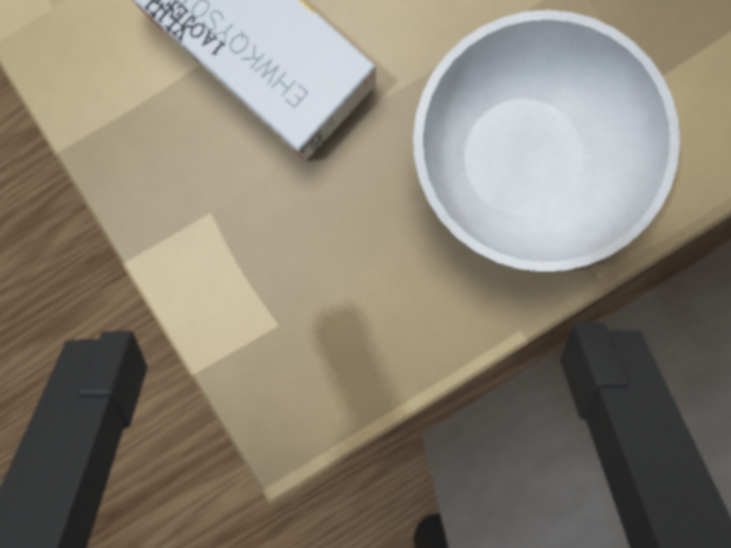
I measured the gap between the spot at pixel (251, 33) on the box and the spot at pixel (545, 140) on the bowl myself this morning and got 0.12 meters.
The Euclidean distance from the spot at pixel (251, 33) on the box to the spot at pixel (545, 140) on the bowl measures 0.12 meters.
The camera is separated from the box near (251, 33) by 0.21 meters.
